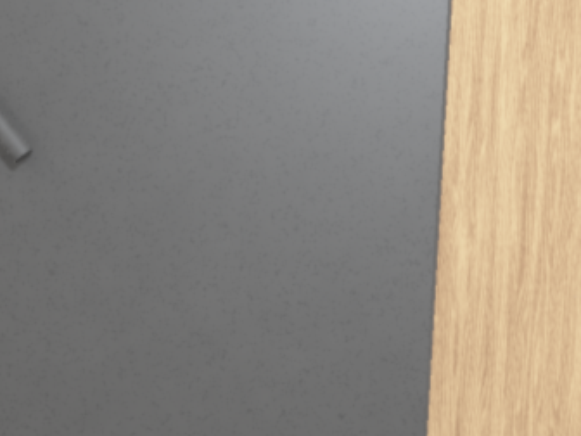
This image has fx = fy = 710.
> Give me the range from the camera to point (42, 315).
0.232m
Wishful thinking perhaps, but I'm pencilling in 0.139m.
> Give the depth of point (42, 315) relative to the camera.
0.232m
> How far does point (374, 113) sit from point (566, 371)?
0.777m
